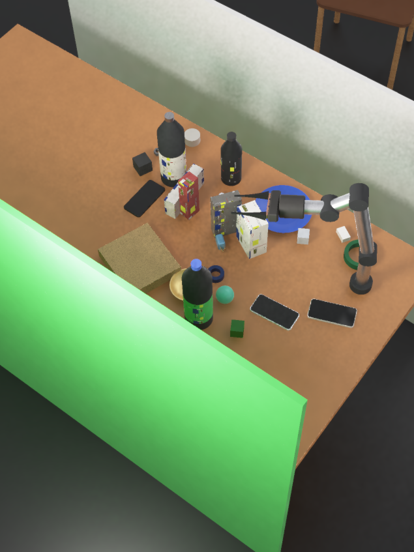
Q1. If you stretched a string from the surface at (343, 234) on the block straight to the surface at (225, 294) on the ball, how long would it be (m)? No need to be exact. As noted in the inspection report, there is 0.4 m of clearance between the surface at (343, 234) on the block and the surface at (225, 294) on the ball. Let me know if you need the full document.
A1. 0.4 m

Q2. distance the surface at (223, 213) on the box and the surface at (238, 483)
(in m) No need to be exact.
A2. 0.7 m

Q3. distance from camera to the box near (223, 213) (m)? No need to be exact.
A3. 2.6 m

